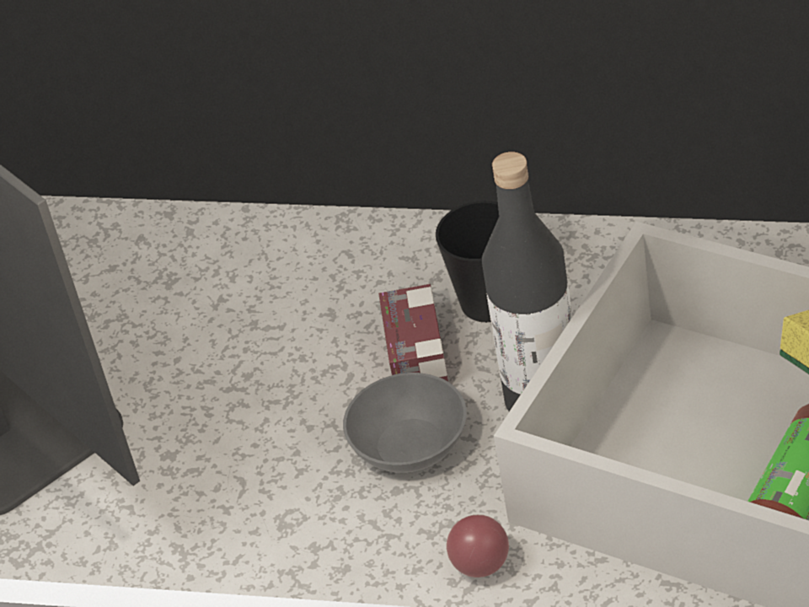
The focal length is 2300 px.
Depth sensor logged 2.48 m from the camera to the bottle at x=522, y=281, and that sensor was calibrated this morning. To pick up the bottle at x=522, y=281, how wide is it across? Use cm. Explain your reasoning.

Depth ≈ 248.0 cm (given)
Edges: (485, 285), (565, 273)
Size in the image = √((565 - 485)² + (285 - 273)²) = 81 px
True size = depth × size in the image / focal length = 248.0 × 81 / 2300 = 8.7 cm
